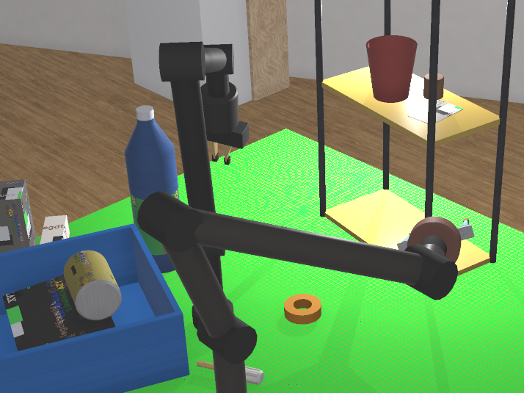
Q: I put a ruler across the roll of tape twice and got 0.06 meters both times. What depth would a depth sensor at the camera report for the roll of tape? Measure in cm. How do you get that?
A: Physical span = 6.0 cm (from the question)
Edges: (284, 309), (321, 309)
Span in the image = 321 - 284 = 37 px
Focal length ≈ 1060 px
Distance from the camera = focal length * physical span / span in the image = 1060 * 6.0 / 37 = 171.9 cm
